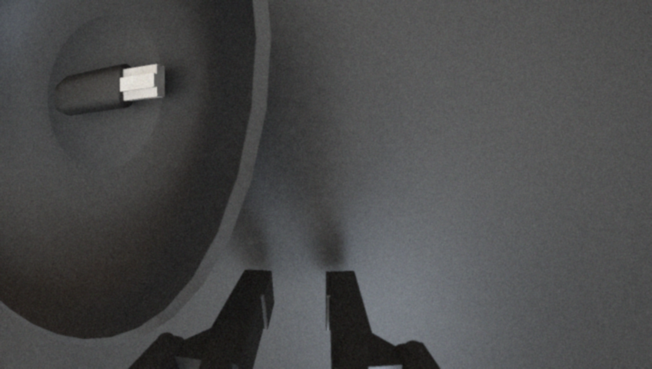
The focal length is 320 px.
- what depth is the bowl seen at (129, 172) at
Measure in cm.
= 11.5
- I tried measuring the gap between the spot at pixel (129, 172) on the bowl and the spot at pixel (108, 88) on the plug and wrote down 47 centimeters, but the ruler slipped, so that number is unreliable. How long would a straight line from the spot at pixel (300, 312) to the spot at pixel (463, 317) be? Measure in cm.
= 7.8
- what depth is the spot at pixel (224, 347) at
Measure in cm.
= 7
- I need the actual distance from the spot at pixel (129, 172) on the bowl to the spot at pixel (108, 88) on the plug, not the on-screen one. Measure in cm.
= 3.5
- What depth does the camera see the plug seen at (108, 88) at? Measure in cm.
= 9.7
